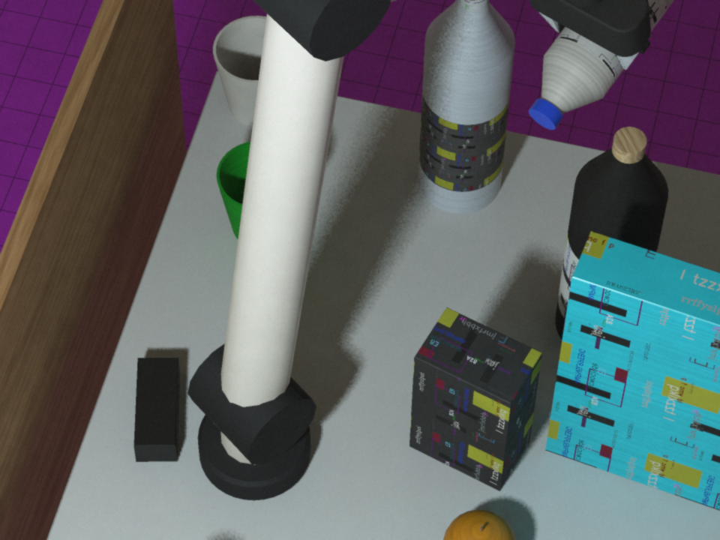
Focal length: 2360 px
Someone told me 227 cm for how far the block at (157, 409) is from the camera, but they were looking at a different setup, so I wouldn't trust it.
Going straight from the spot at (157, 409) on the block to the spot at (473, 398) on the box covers 33 cm.
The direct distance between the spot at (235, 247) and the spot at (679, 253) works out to 46 cm.
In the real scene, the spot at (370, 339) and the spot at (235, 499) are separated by 22 cm, point to point.
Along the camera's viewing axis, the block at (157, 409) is 231 cm out.
